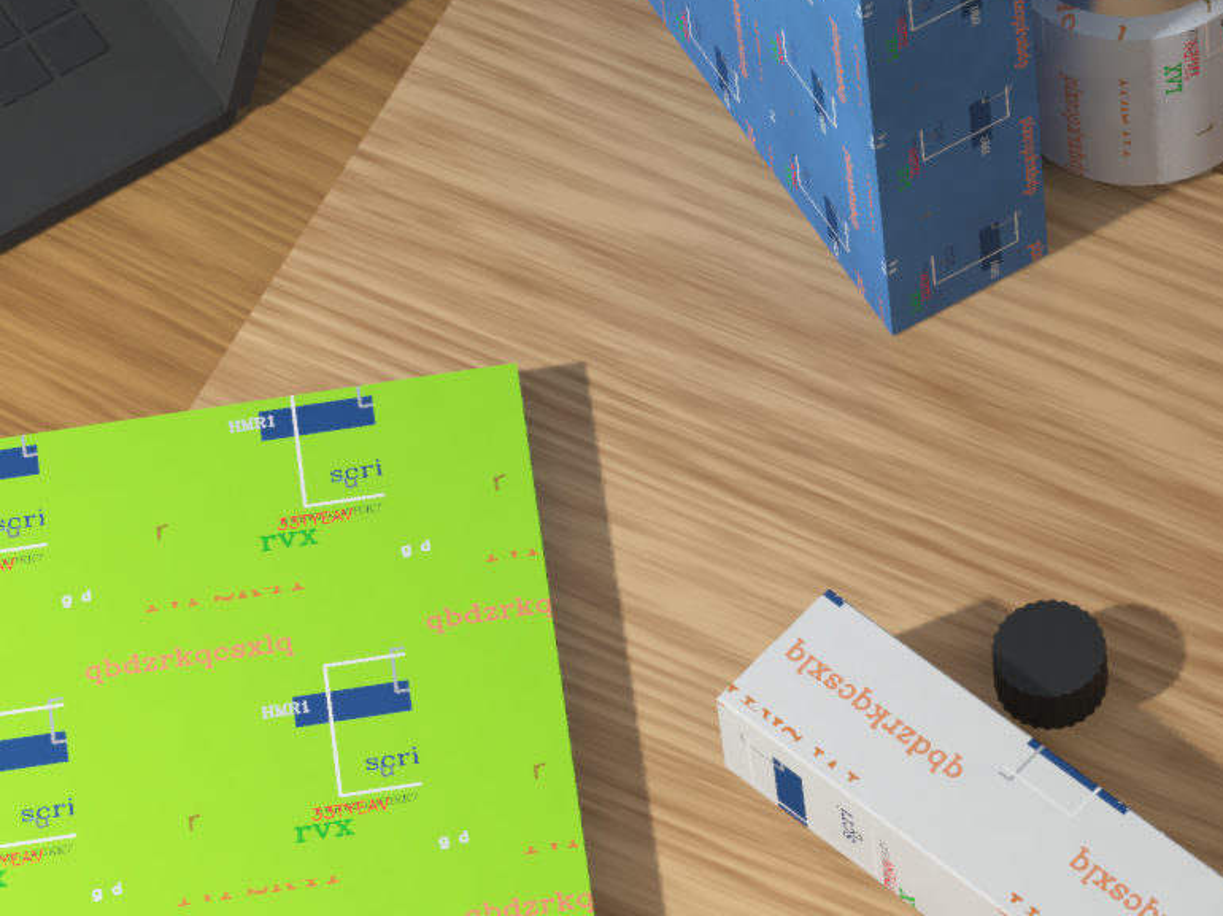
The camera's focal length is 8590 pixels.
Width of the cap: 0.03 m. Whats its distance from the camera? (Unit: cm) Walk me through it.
Actual span = 3.0 cm (your figure)
Edge pixels: (993, 668), (1105, 661)
Apparent span = sqrt((1105 - 993)**2 + (668 - 661)**2) = 112 px
Depth = focal length * actual span / apparent span = 8590 * 3.0 / 112 = 230.1 cm
